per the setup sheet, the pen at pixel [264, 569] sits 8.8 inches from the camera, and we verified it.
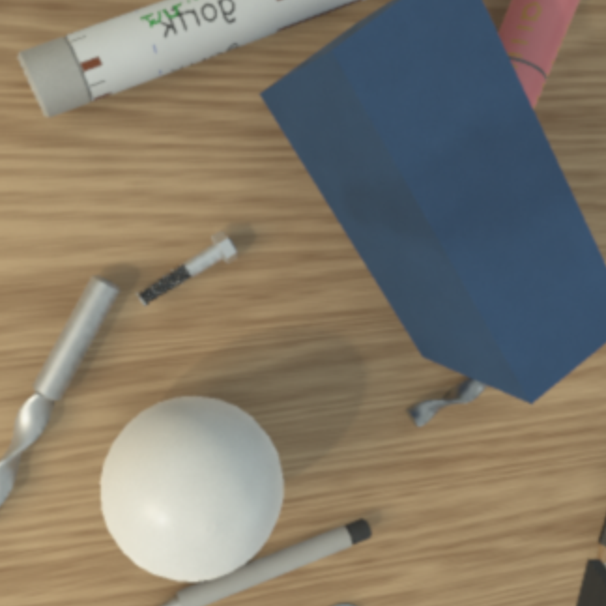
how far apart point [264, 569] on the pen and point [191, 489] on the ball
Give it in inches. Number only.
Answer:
3
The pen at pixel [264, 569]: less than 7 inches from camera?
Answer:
Nope
